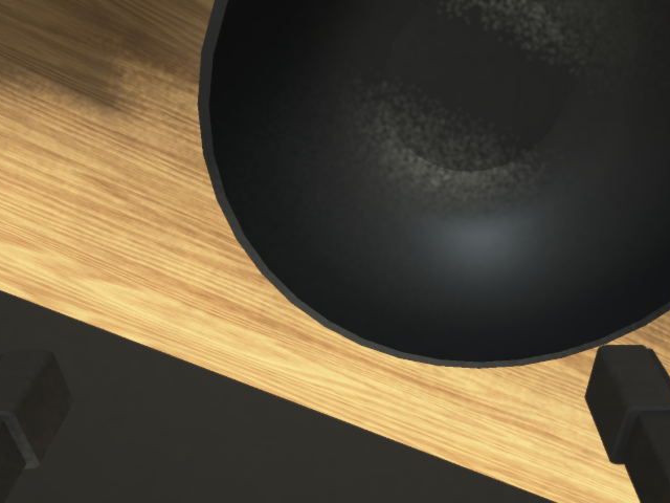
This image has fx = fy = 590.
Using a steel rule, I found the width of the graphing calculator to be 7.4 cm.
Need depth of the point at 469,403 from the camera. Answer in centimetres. 29 cm
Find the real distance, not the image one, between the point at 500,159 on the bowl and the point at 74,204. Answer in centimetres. 17 cm
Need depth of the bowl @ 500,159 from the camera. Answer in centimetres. 21.5 cm
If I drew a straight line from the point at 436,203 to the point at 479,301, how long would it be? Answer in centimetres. 4 cm
